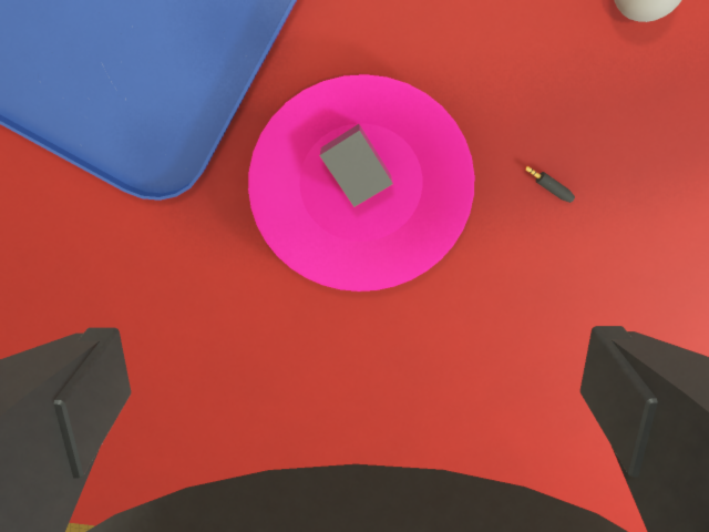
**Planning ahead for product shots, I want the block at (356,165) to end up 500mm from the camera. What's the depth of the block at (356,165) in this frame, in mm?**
408

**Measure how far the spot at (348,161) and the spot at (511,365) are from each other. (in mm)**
247

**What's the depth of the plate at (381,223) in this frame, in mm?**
452

